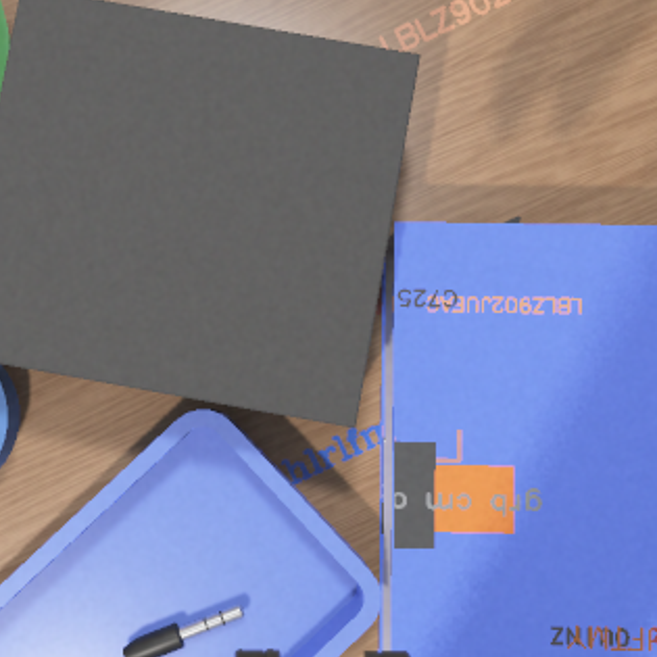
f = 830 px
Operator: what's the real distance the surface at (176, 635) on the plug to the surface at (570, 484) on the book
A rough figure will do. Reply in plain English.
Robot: Roughly 7 inches in a straight line.
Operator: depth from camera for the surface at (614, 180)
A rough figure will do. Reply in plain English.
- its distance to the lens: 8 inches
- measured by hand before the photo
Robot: It's 8 inches, as stated.
